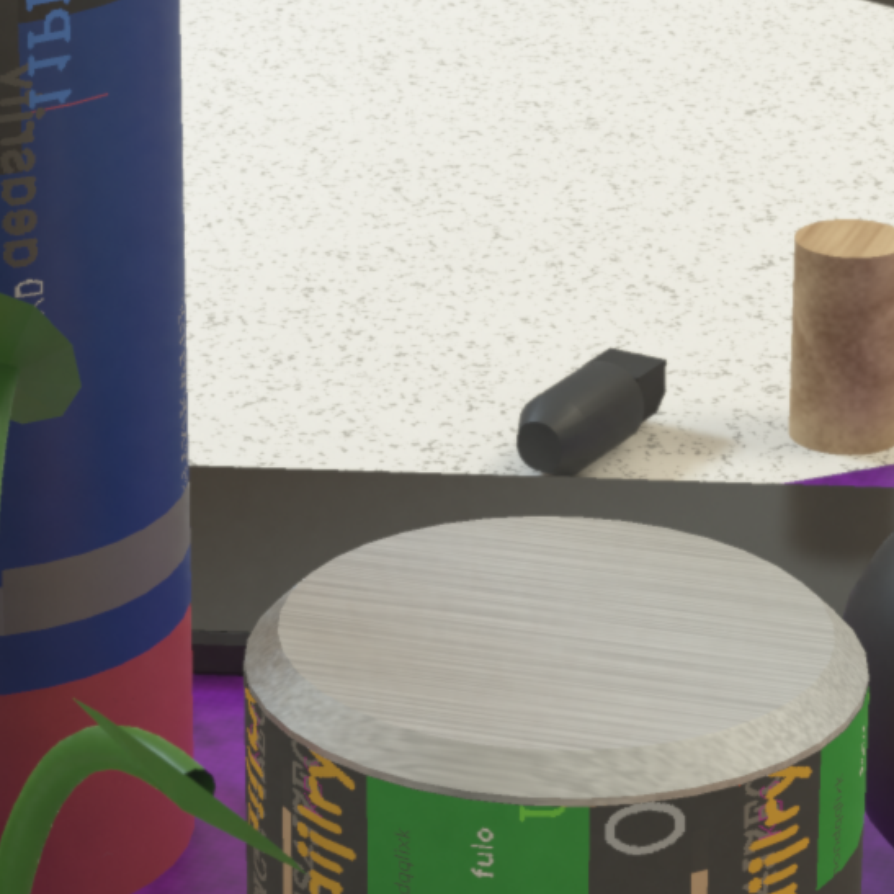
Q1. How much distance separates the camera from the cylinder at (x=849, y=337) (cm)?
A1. 87 cm.

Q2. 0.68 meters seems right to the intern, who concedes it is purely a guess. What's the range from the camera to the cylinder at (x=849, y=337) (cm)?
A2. 87 cm.

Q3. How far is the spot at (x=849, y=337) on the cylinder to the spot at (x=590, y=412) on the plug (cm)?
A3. 5.1 cm.

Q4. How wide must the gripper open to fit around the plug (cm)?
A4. 1.6 cm.

